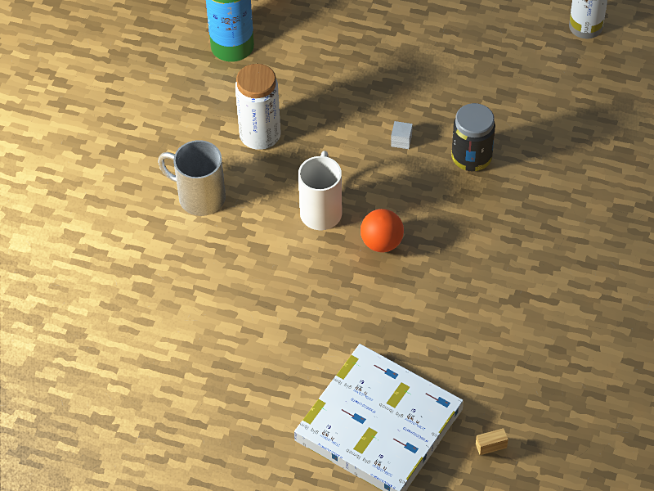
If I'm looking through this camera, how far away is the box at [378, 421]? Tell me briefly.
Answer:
Approximately 270 centimeters.
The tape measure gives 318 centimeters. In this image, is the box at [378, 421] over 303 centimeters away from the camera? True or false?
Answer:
True
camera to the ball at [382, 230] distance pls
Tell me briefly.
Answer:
336 centimeters from the camera.
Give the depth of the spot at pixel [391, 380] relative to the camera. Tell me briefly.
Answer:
323 centimeters from the camera.
